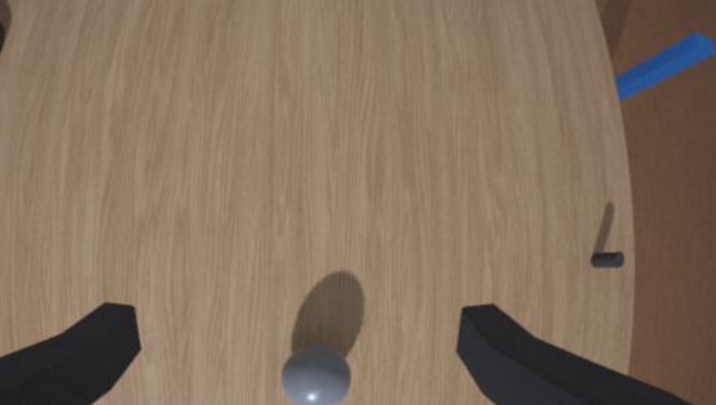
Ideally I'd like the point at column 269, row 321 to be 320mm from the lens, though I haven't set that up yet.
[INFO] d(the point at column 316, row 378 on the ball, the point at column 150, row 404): 188mm
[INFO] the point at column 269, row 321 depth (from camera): 407mm
